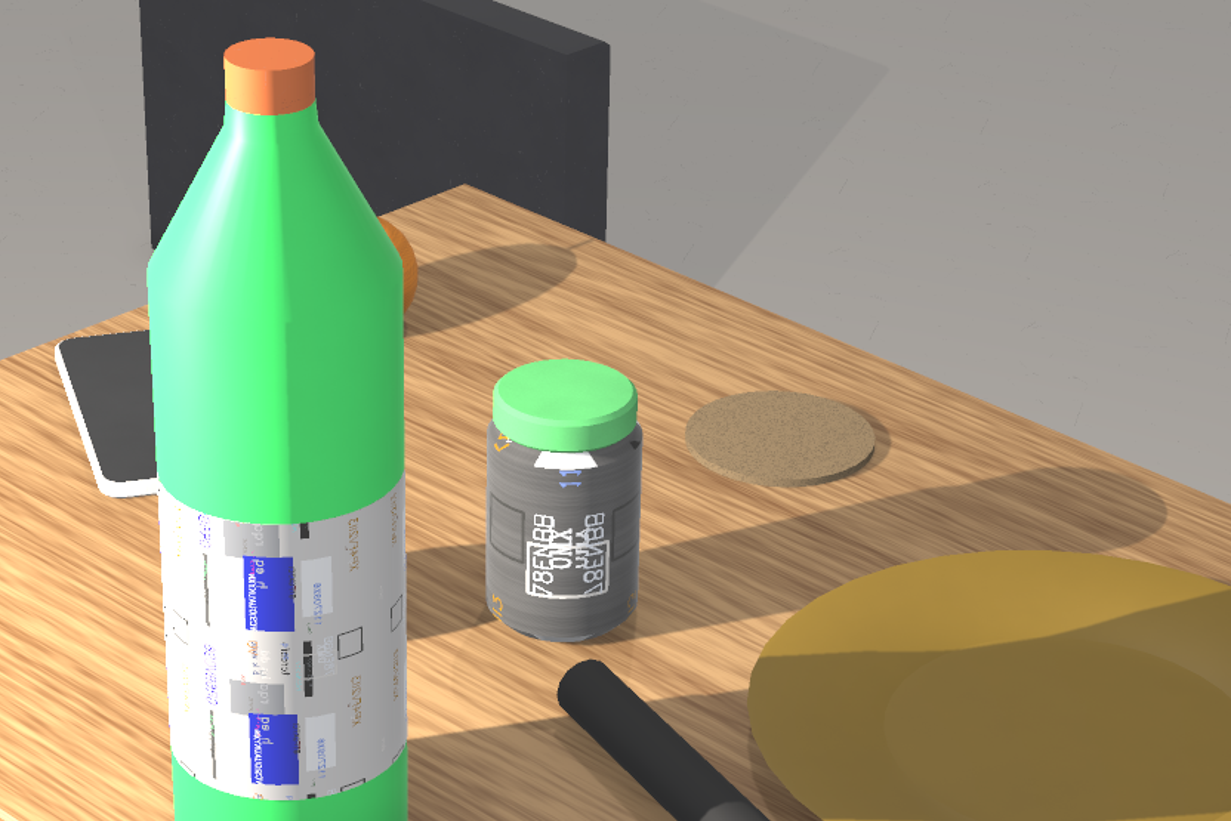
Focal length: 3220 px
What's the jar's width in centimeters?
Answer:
6.3
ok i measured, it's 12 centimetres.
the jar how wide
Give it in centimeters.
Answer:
12
